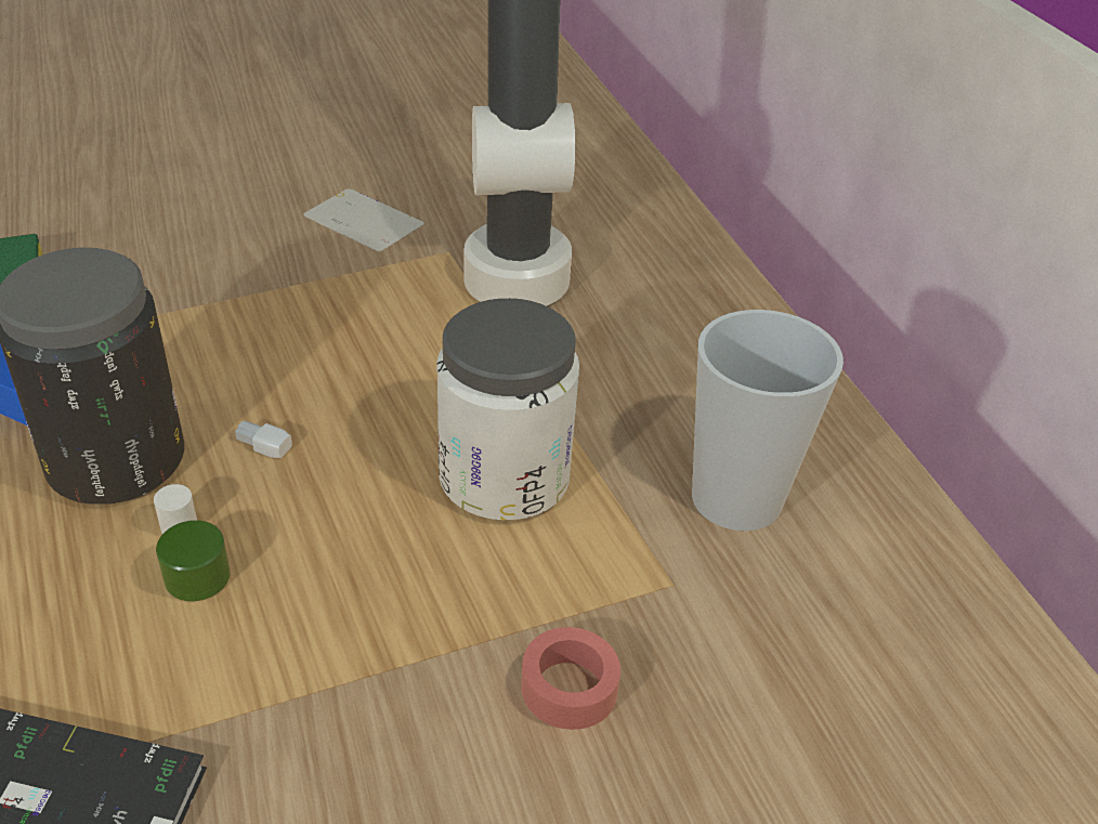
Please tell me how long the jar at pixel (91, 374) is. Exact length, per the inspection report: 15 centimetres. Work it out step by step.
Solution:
Physical size ≈ 15.0 cm (from the question)
No estimate is needed, so the answer is 15.0 cm.
